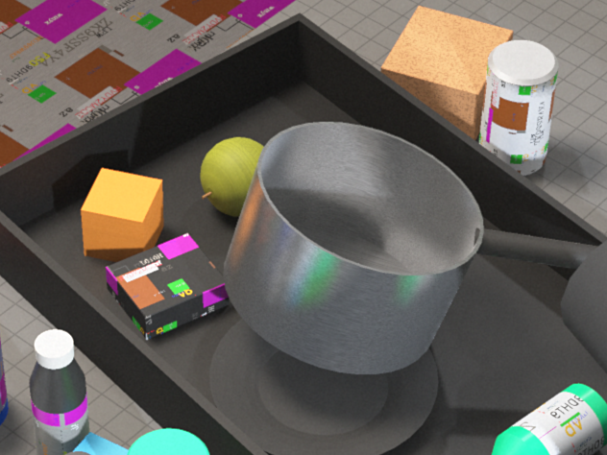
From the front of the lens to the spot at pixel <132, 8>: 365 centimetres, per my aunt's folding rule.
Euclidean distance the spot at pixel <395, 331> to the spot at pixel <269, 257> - 14 centimetres
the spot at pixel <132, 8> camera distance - 365 centimetres
